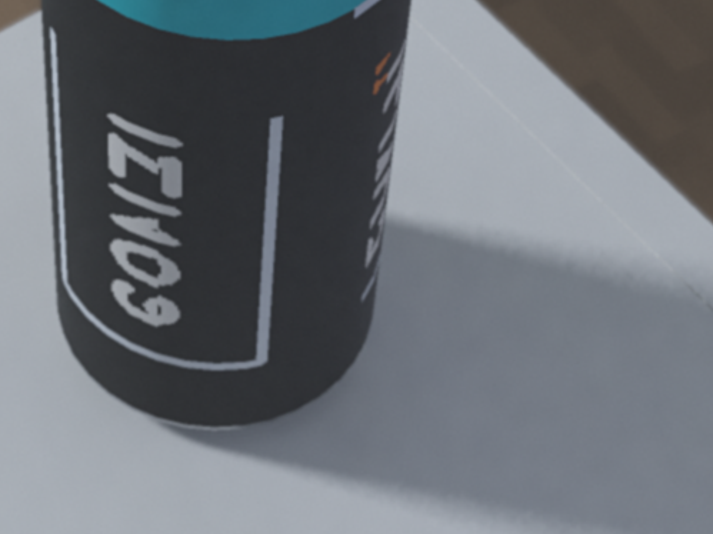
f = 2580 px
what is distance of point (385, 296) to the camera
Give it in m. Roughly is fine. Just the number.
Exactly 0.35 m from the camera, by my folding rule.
0.35
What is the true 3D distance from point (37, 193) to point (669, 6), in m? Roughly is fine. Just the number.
1.12
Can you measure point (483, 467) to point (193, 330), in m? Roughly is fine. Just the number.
0.05
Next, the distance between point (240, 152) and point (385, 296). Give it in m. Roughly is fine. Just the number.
0.07
